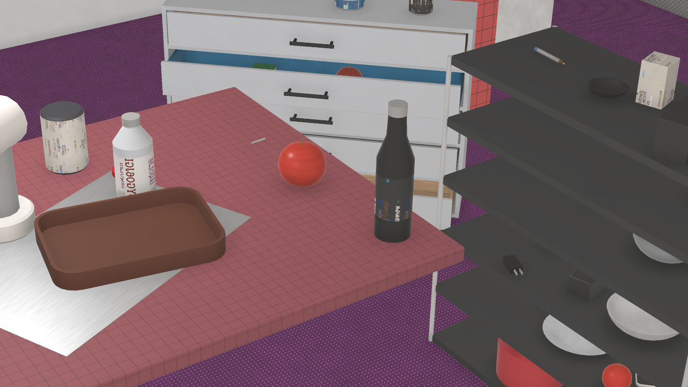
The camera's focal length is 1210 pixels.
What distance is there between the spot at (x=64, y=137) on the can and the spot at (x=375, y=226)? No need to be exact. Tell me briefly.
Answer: Roughly 0.6 meters.
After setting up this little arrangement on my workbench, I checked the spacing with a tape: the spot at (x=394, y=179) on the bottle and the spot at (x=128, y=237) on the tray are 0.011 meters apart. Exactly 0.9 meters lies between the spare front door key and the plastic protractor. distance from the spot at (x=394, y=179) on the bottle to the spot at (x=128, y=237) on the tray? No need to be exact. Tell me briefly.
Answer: 0.011 meters can't be right. It looks like about 0.4 meters.
